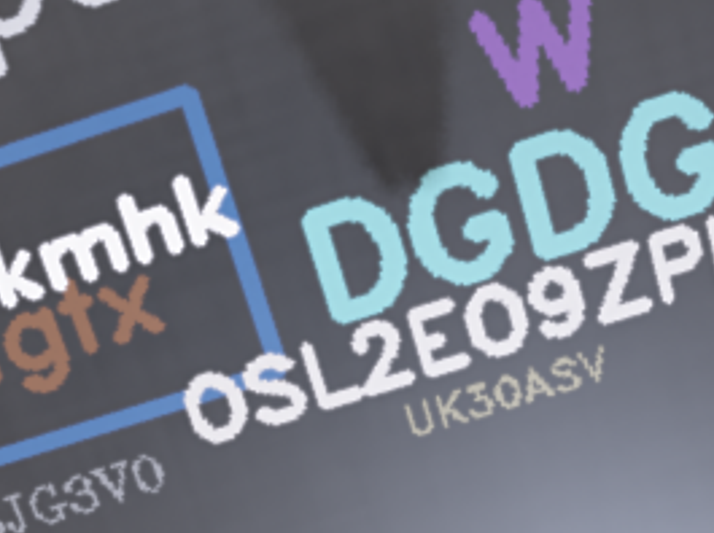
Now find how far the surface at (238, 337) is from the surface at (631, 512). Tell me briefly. Roughly 5.6 cm.
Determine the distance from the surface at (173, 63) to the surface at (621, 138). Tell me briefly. ~5.4 cm
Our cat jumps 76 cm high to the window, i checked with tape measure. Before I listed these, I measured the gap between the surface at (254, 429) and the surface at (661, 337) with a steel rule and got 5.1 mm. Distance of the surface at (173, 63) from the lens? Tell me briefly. I'd estimate 15.3 cm.
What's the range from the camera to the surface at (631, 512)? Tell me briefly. It's roughly 17.5 cm from the lens.
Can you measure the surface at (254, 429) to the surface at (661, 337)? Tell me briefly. 5.1 mm can't be right. It looks like about 5.1 cm.
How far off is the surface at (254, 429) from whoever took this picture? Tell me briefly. Depth: 16.6 cm.
